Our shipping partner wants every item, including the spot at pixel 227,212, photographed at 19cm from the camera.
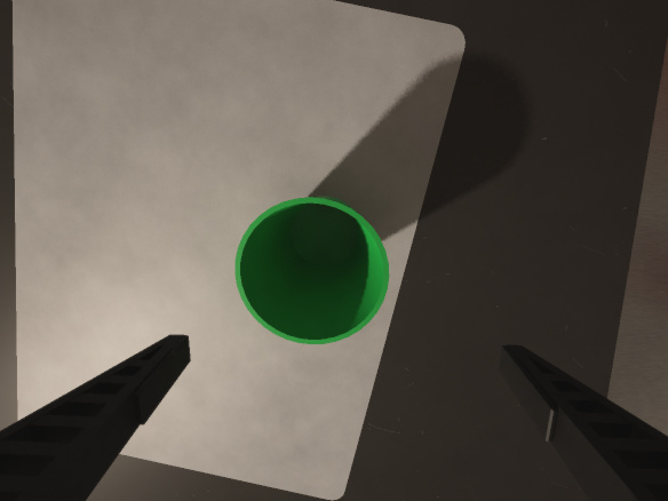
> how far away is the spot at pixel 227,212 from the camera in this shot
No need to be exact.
31cm
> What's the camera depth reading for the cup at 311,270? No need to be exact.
30cm
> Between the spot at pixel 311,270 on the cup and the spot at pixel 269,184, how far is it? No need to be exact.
8cm
